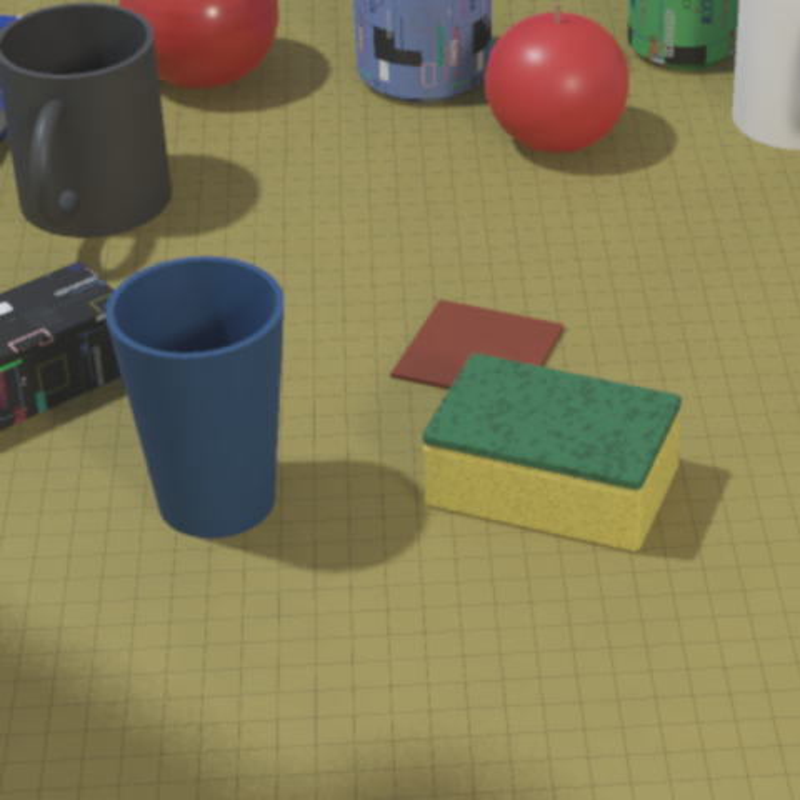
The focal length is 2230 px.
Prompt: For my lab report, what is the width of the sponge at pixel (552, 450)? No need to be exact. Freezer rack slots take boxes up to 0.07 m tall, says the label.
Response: approximately 0.07 m

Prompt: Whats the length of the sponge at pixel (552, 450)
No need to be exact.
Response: approximately 0.1 m

